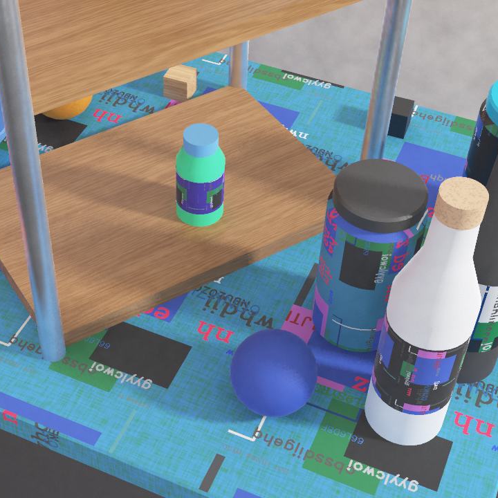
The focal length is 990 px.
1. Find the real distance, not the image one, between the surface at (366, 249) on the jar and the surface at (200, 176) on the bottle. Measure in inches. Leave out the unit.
7.2
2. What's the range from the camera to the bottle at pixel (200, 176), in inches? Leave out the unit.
33.4
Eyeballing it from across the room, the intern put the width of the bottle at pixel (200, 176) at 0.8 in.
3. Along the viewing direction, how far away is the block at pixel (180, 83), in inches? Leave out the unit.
40.5
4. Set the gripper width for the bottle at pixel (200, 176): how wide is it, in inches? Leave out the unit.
1.6
